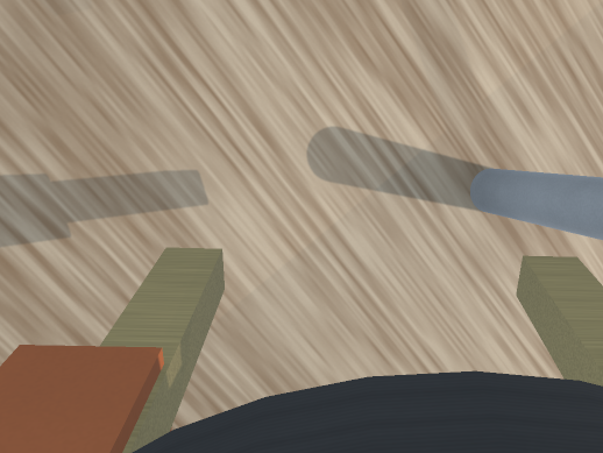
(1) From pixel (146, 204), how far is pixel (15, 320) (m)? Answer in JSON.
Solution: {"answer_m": 0.063}
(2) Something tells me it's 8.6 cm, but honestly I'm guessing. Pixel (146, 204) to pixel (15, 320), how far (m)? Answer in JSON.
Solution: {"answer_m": 0.063}
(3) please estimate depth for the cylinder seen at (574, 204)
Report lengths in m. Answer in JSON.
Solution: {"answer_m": 0.164}
